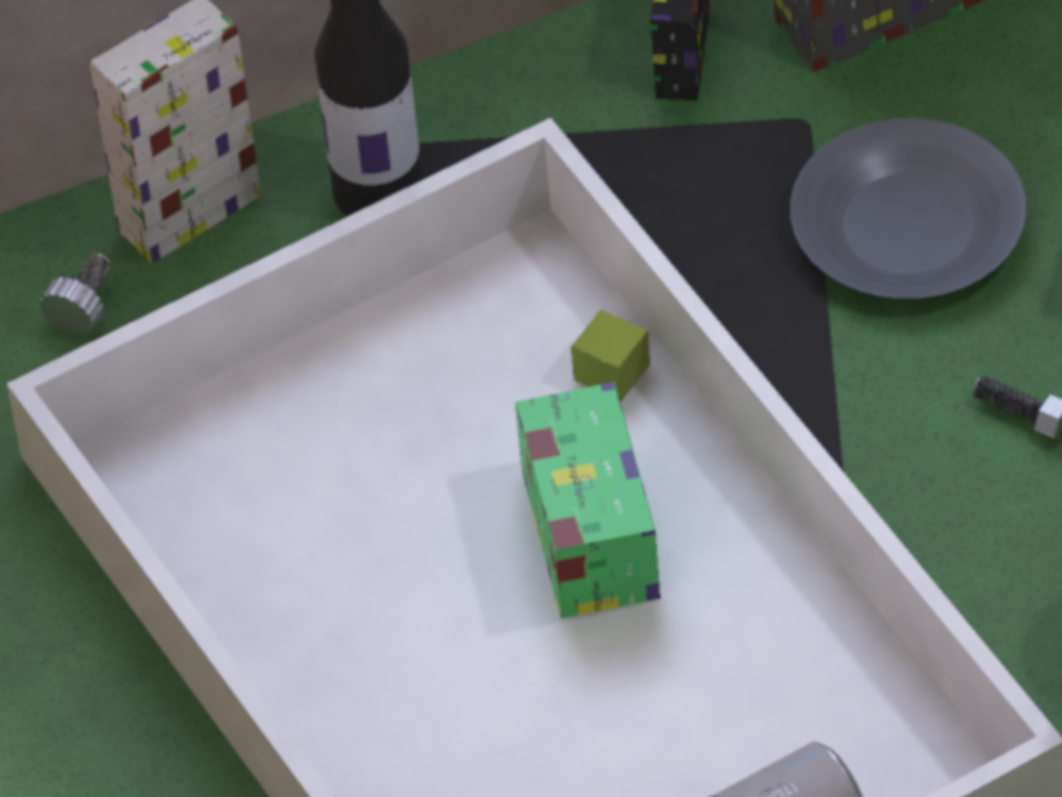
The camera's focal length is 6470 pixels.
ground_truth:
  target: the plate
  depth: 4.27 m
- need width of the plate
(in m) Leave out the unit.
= 0.15
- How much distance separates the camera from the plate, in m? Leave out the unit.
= 4.27
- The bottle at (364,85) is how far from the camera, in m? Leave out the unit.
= 4.15
